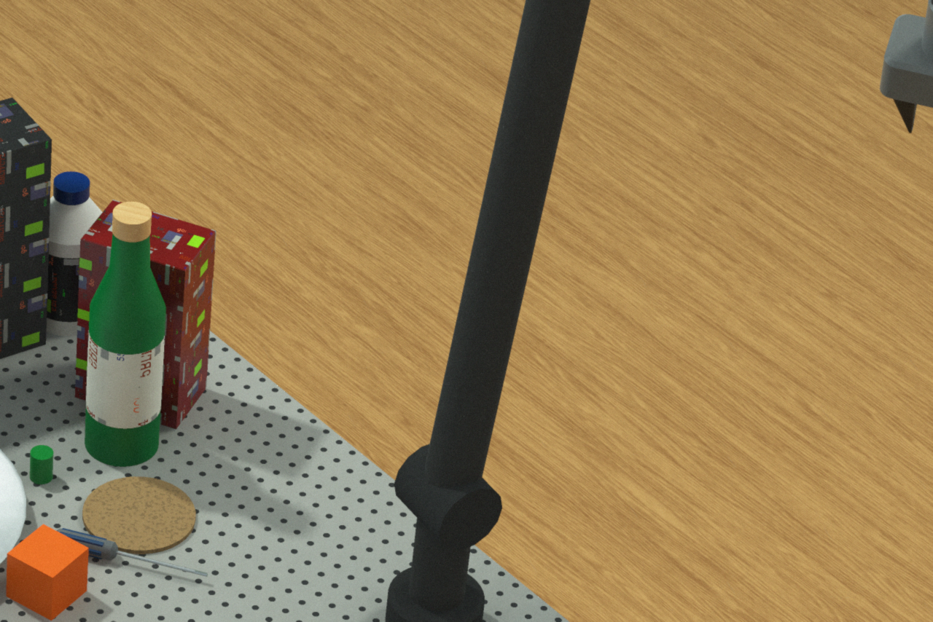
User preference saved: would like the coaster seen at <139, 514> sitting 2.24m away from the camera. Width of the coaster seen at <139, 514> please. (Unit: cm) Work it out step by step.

Depth ≈ 294.7 cm
Edges: (82, 515), (194, 515)
Apparent size = 194 - 82 = 112 px
Focal length ≈ 3730 px
True size = depth × apparent size / focal length = 294.7 × 112 / 3730 = 8.8 cm
